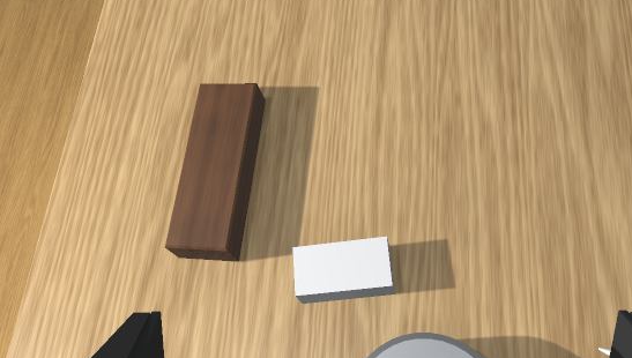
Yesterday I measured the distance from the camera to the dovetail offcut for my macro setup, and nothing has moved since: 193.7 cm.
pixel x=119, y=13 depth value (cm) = 53.4
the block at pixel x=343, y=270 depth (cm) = 38.7
